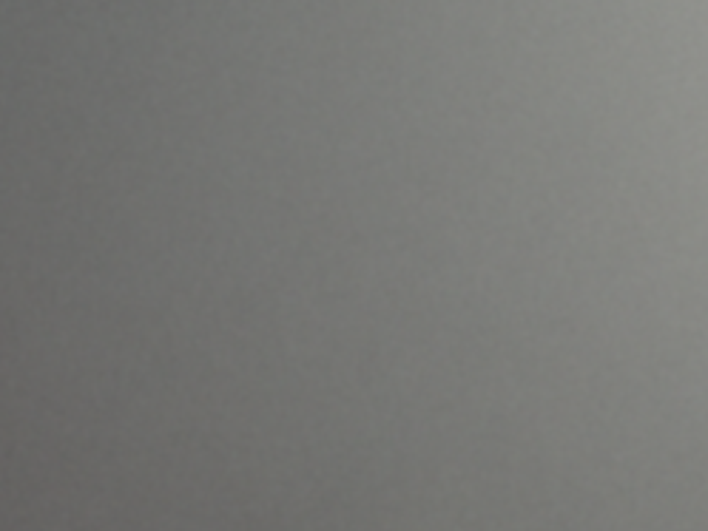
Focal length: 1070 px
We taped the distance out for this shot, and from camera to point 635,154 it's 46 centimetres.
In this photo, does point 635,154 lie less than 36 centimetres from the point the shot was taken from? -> no
